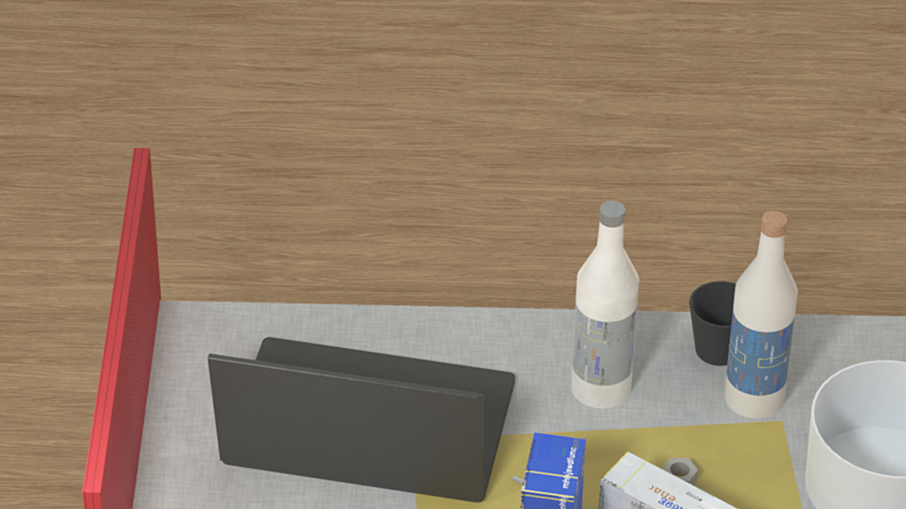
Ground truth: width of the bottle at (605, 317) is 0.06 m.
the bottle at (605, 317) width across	0.06 m
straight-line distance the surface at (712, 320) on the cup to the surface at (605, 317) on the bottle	0.19 m
